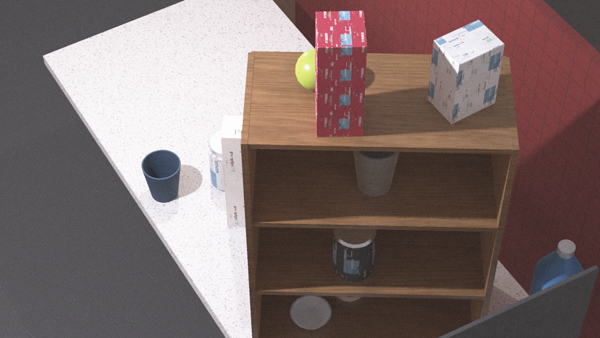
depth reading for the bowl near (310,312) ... 245 centimetres.
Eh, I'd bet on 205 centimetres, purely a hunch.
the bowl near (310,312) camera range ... 245 centimetres.
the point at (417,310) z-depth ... 245 centimetres.
